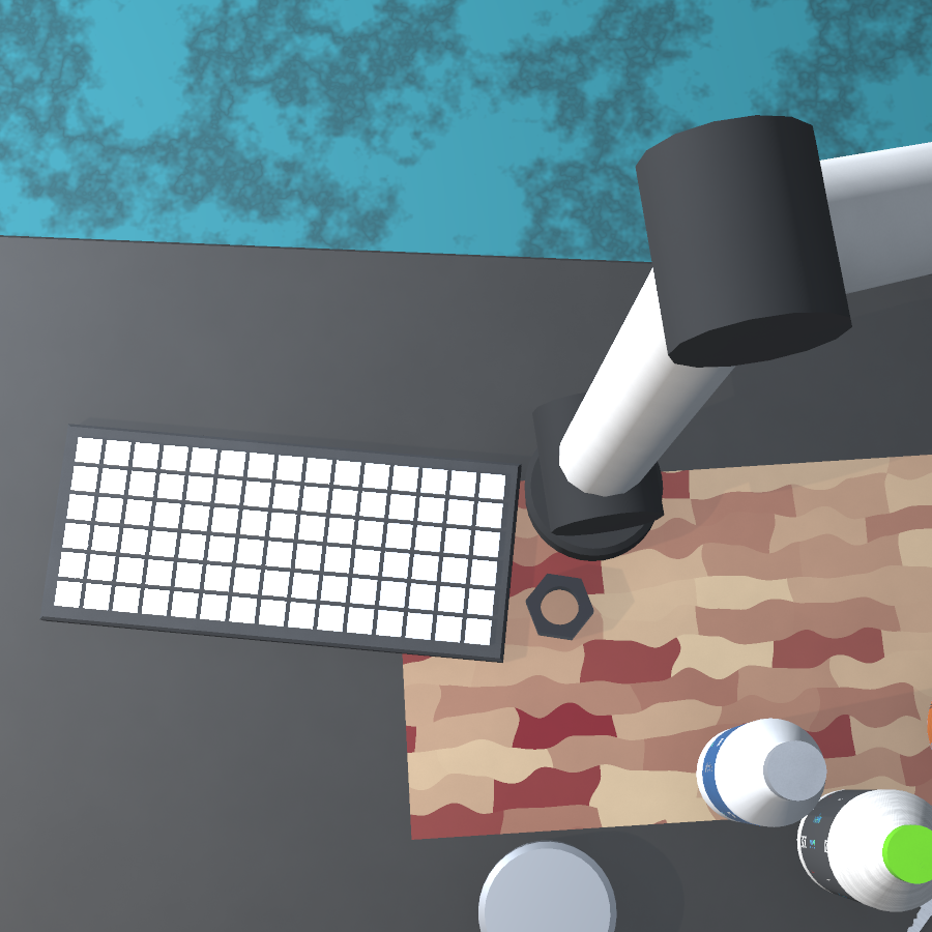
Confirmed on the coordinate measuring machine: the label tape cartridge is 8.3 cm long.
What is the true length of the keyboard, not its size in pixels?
30 cm
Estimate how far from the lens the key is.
106.2 cm
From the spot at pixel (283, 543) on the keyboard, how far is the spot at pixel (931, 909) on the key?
47.3 cm
